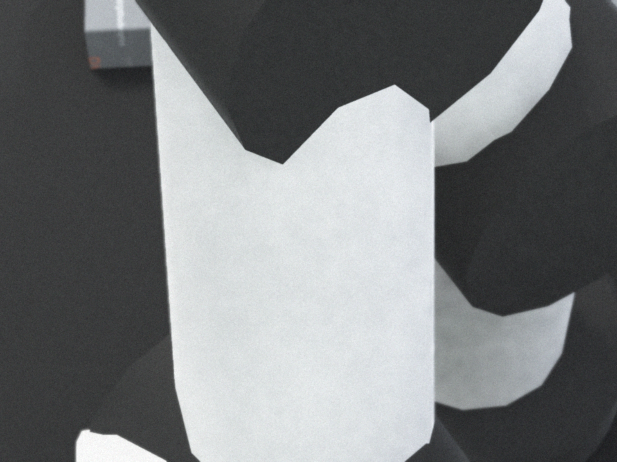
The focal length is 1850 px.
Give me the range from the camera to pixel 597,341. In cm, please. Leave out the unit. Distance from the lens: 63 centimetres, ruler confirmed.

63

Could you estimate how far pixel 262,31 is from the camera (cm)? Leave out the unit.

36.6

